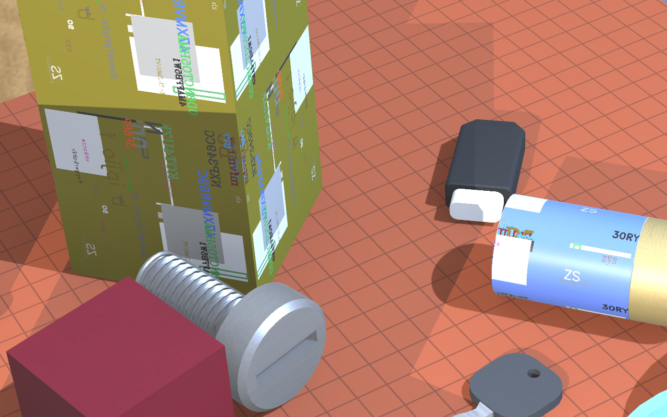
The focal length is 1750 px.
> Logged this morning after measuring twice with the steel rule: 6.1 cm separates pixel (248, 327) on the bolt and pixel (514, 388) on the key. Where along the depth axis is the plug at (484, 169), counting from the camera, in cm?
43.6
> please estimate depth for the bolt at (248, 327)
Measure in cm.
37
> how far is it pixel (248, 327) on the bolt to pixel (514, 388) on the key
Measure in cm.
6.1
